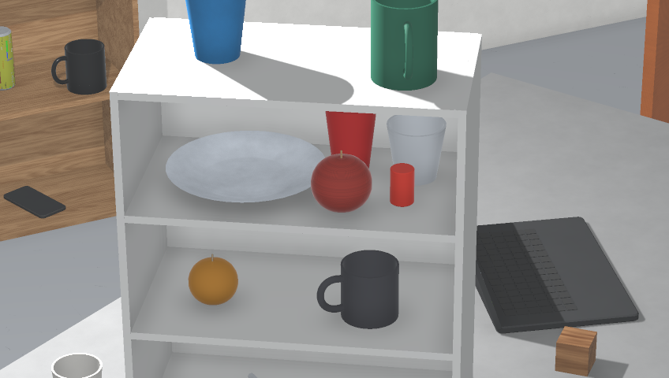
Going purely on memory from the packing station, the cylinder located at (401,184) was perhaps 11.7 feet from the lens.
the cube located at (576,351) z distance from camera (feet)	10.6
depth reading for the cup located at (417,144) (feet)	9.6
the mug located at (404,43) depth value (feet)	9.2
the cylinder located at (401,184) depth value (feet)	9.5
